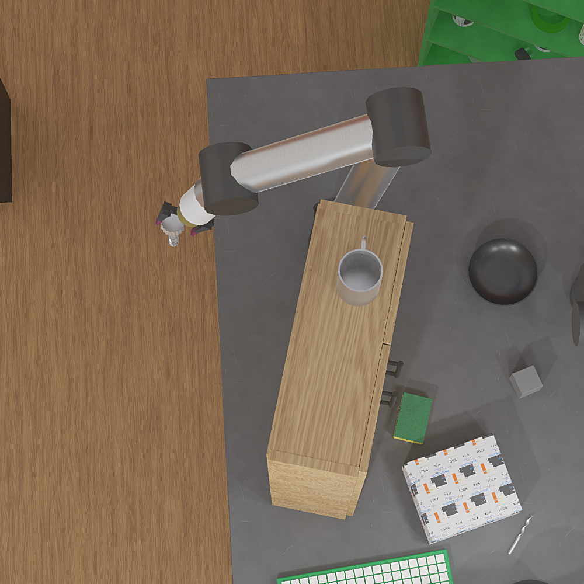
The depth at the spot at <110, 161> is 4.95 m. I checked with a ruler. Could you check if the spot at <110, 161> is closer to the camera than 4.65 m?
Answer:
no
